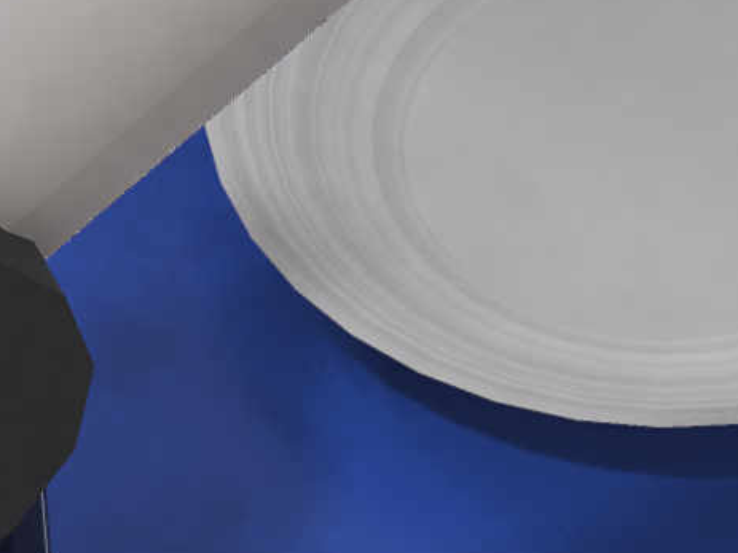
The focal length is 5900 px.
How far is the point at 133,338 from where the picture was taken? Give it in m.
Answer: 1.166
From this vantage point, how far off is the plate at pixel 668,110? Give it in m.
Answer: 1.2
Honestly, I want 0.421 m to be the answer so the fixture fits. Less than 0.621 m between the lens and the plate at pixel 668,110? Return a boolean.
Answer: False
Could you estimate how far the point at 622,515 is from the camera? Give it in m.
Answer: 1.134
